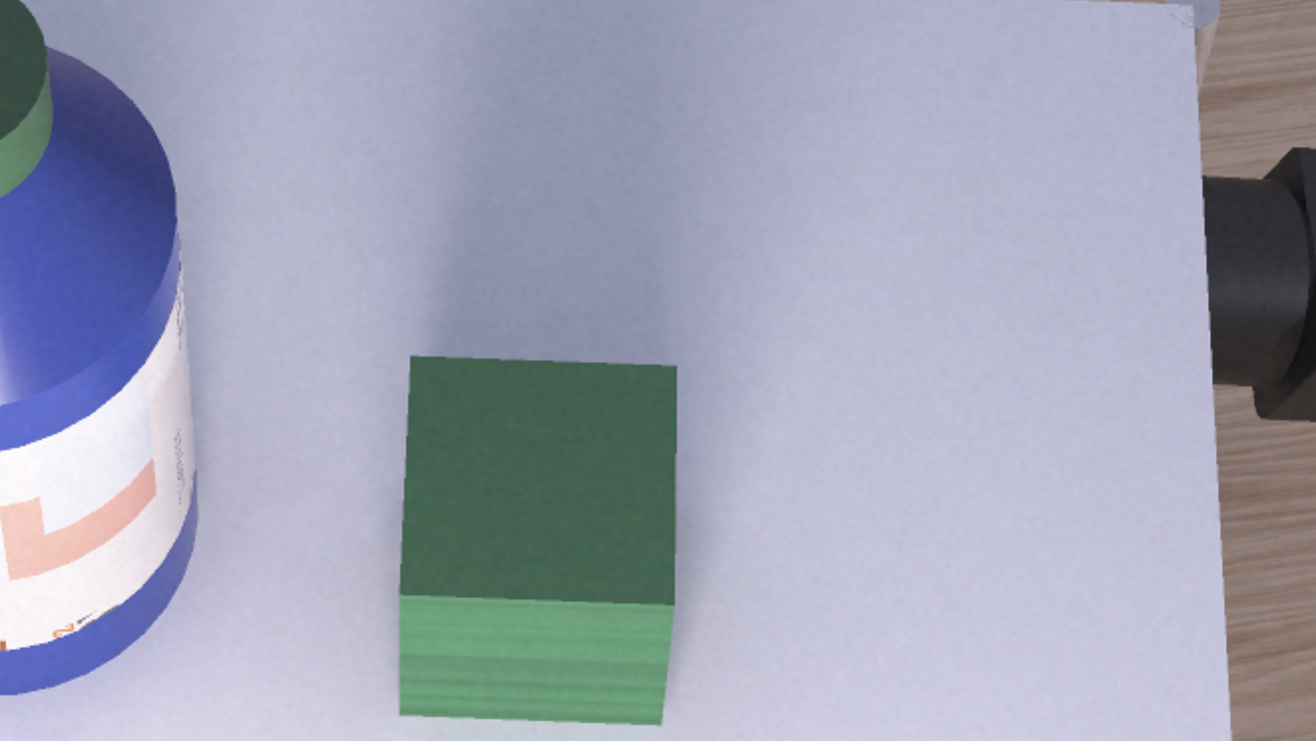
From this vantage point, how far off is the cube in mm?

662

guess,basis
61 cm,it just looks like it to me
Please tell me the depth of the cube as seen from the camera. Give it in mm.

662

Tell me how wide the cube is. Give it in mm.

38

